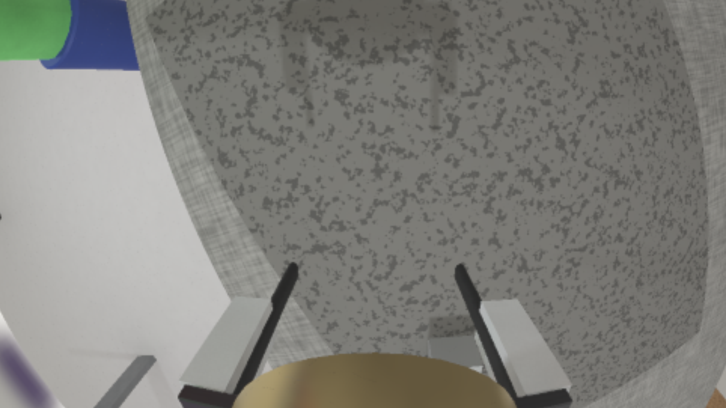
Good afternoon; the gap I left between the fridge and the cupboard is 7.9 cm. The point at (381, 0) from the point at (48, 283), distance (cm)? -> 273.1
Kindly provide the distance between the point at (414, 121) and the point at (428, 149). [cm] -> 2.2
